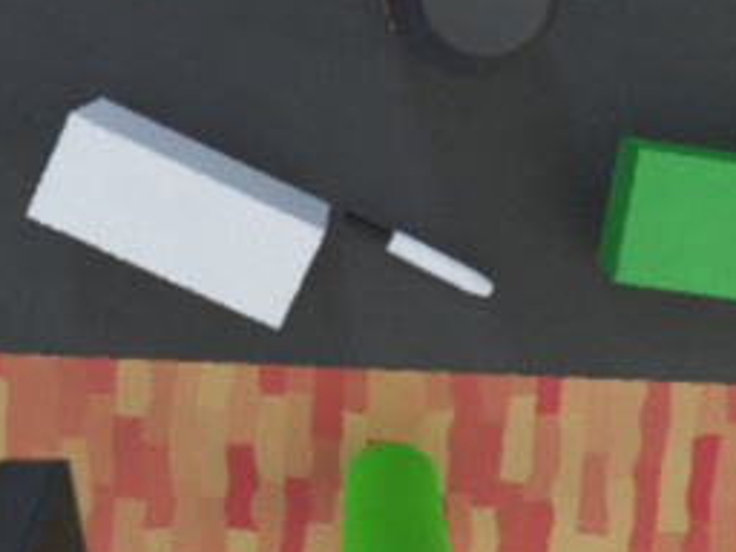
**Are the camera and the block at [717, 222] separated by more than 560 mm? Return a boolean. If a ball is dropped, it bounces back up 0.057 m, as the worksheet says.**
False

